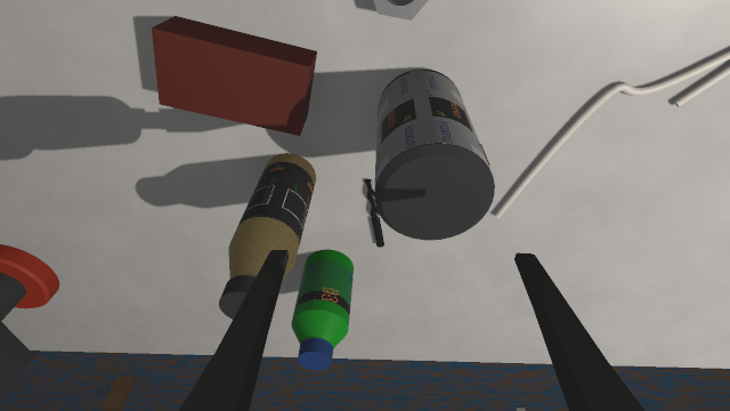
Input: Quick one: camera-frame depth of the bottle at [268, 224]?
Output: 26.3 centimetres.
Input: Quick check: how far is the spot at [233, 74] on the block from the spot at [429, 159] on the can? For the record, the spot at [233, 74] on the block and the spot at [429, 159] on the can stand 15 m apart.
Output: About 15.3 centimetres, going by the photo. Is 15 m a typo?
